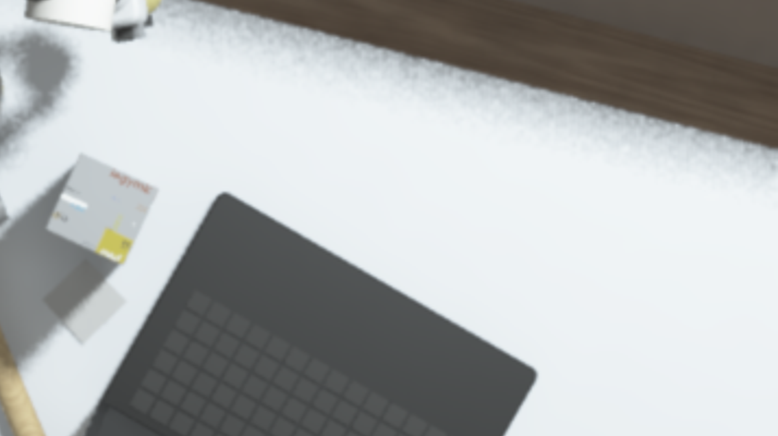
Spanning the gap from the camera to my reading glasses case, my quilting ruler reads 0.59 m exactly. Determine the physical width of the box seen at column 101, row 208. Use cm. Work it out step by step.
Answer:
Depth ≈ 298.7 cm
Endpoints: (64, 191), (140, 226)
Apparent size = √((140 − 64)² + (226 − 191)²) = 84 px
Focal length ≈ 3790 px
Actual size = depth × apparent size ÷ focal length = 298.7 × 84 ÷ 3790 = 6.6 cm
